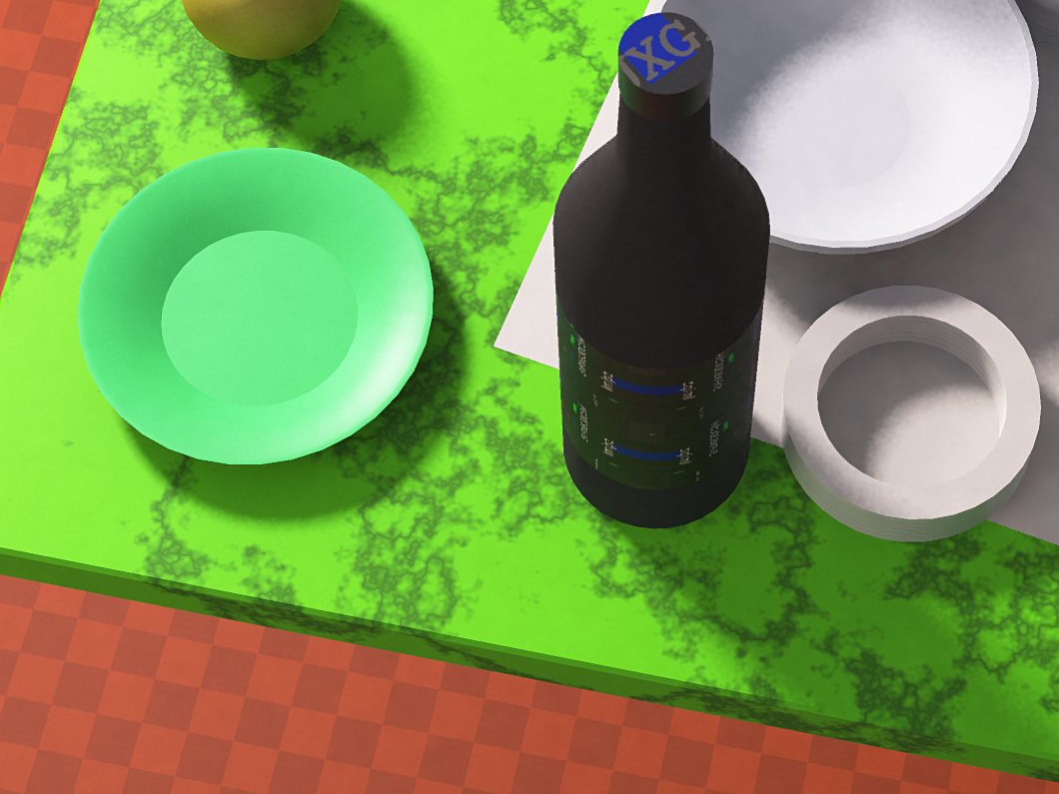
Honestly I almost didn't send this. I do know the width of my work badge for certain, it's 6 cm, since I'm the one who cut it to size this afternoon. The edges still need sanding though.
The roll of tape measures 10.3 cm across.
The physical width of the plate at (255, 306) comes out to 14.5 cm.
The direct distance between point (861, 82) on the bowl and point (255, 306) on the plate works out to 27.7 cm.
